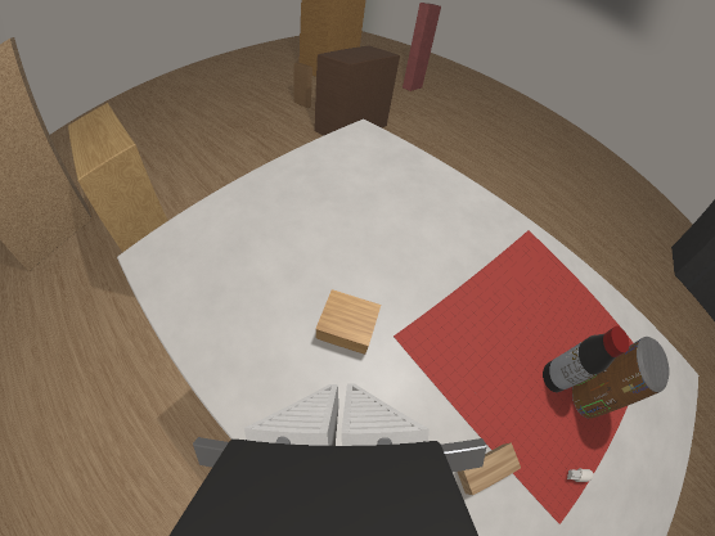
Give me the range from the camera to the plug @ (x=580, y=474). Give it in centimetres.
23
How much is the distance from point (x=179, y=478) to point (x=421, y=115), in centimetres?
300
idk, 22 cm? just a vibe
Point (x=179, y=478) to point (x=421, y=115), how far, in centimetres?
300
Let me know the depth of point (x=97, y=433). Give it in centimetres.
83
